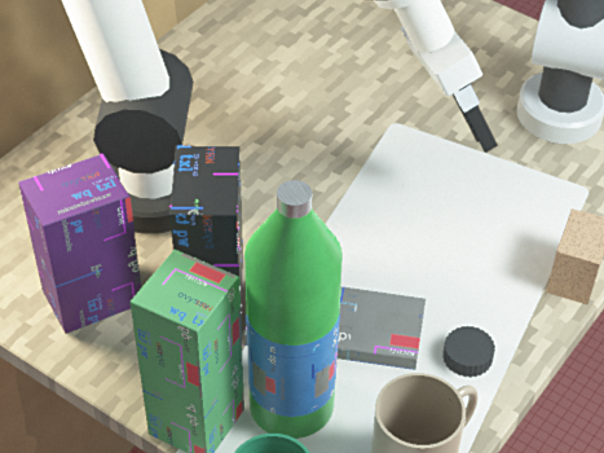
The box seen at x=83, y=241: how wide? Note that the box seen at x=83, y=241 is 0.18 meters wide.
According to the information above, 0.18 meters.
